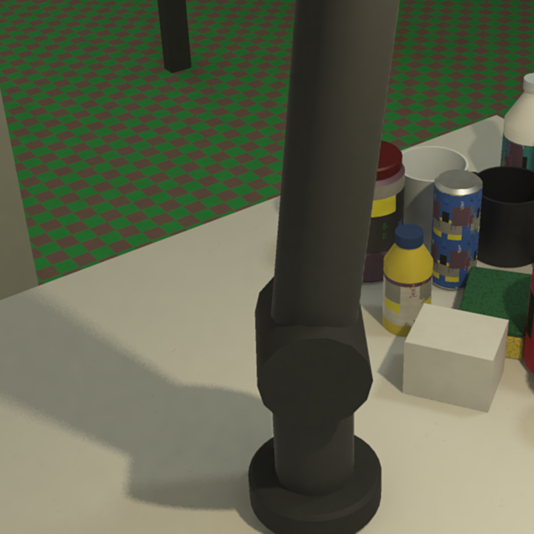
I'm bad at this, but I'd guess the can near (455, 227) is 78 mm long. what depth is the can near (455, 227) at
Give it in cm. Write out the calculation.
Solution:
Physical size ≈ 13.9 cm
Edges: (452, 289), (459, 169)
Apparent size = √((459 - 452)² + (289 - 169)²) = 120 px
Focal length ≈ 1110 px
Depth = focal length · physical size / apparent size = 1110 · 13.9 / 120 = 128.6 cm
